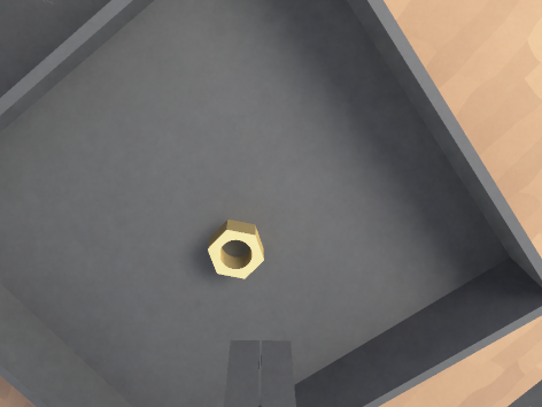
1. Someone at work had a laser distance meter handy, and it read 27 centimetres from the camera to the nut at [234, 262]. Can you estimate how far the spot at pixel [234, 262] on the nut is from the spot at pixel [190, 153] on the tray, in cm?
6.3 centimetres.
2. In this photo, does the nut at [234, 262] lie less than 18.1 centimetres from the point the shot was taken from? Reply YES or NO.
NO.
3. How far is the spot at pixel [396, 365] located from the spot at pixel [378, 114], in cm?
13.1 centimetres.
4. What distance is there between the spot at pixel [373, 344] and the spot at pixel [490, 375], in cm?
8.2 centimetres.
